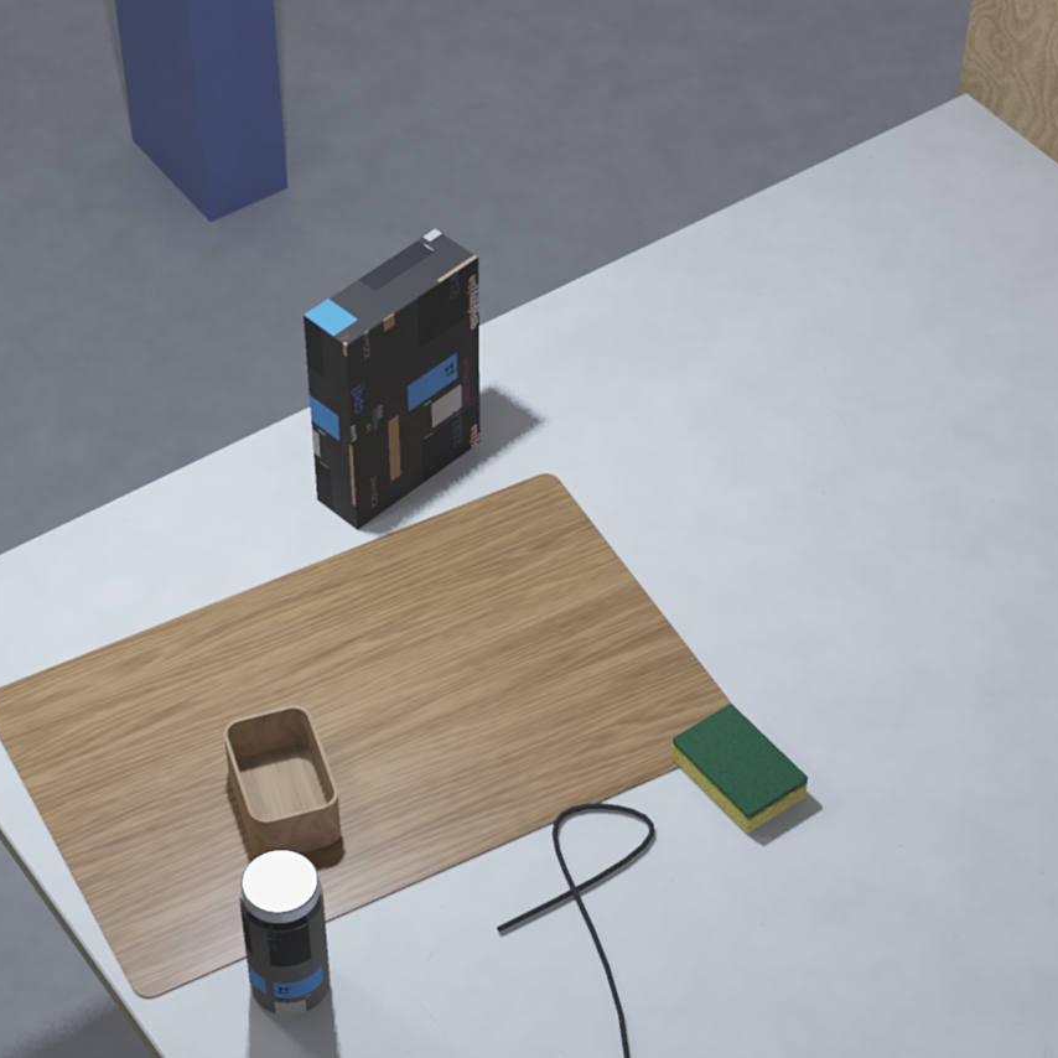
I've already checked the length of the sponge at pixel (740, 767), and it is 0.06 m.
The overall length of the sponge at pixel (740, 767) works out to 0.06 m.
